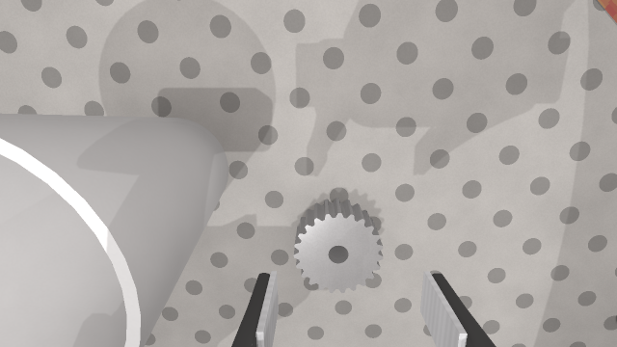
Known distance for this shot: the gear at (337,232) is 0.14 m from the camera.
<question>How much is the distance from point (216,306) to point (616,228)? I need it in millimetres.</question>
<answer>207 mm</answer>
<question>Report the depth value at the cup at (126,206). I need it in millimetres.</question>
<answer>62 mm</answer>
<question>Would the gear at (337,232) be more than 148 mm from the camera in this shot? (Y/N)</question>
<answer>N</answer>
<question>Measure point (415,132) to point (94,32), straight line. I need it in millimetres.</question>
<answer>149 mm</answer>
